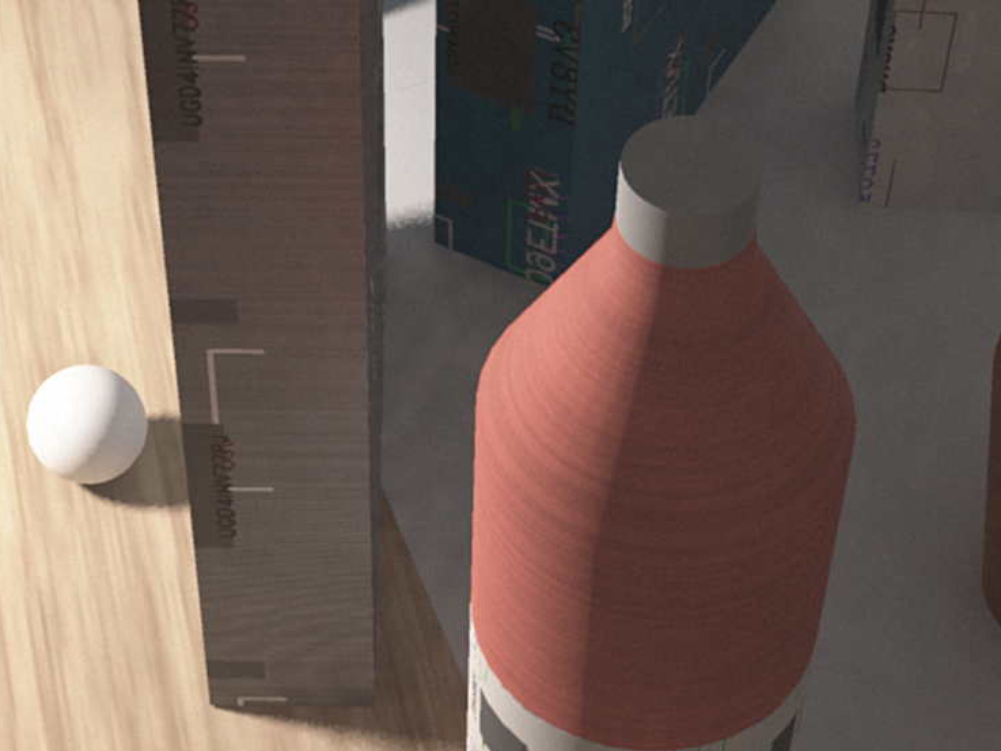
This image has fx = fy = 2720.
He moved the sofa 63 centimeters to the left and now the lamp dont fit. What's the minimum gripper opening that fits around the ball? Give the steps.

Depth ≈ 90.0 cm
Edges: (27, 424), (146, 424)
Size in the image = 146 − 27 = 119 px
Physical size = depth × size in the image / focal length = 90.0 × 119 / 2720 = 3.9 cm
